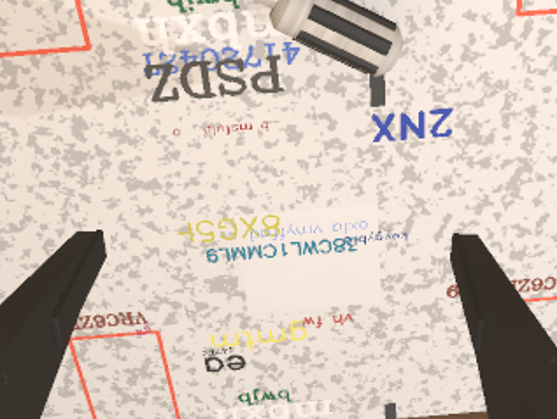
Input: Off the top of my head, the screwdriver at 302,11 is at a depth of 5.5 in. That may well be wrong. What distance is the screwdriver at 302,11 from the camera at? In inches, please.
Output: about 8.2 in
